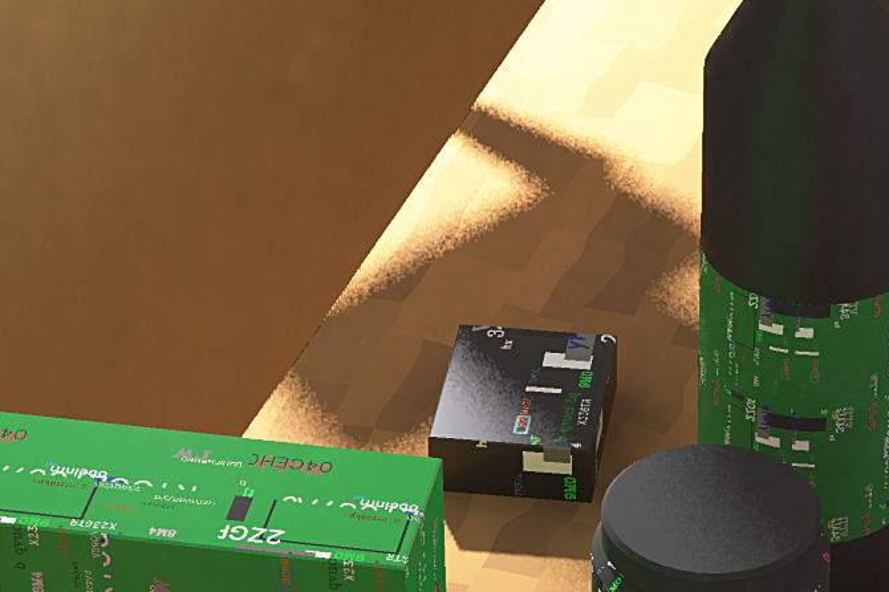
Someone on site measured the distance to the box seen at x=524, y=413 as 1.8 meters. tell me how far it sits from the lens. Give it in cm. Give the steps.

Distance from the camera = 180.0 cm (as stated)
There's nothing to calculate: the depth is 180.0 cm.
